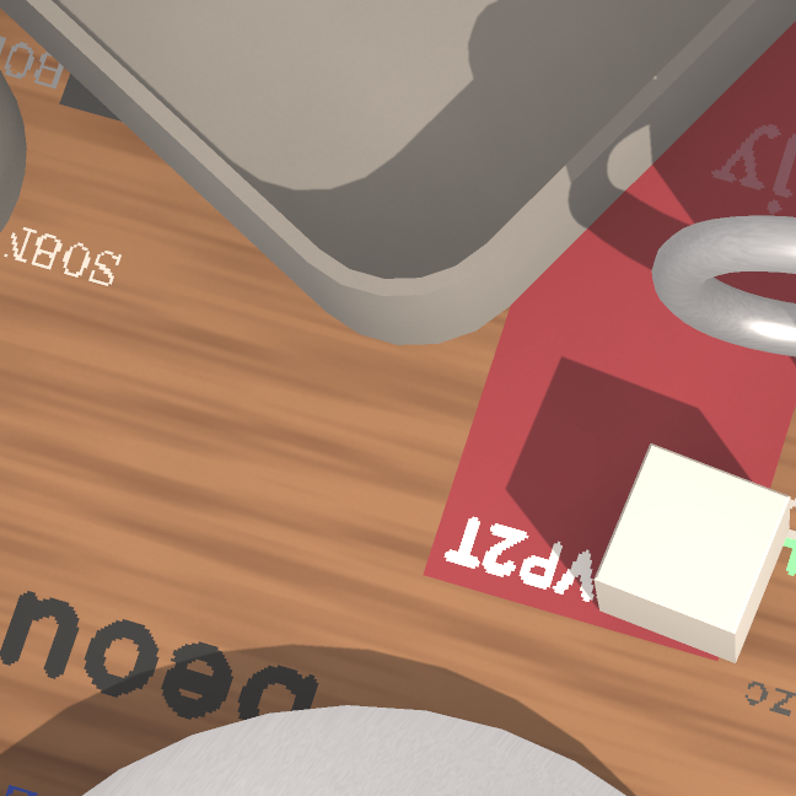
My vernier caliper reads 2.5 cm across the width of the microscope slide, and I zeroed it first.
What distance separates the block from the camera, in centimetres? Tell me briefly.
Roughly 67.8 cm from the viewpoint.
